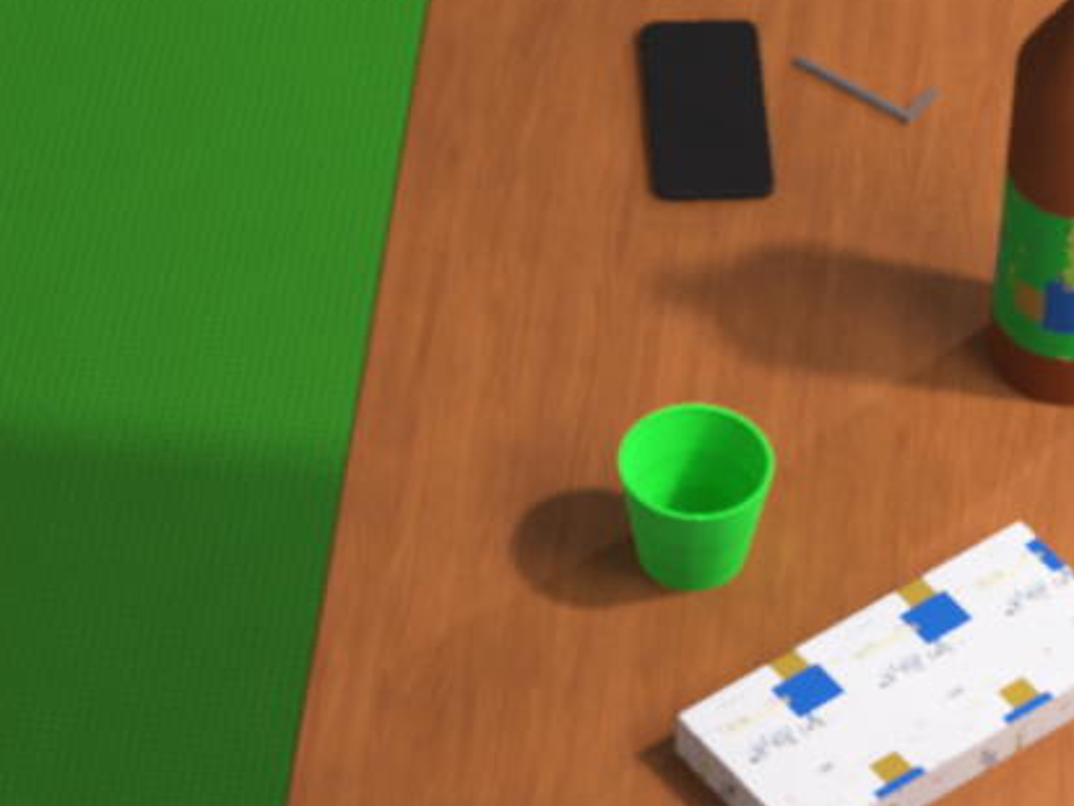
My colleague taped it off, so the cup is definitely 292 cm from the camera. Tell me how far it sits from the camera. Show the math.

Depth = 292.0 cm, as given
So the depth is 292.0 cm.
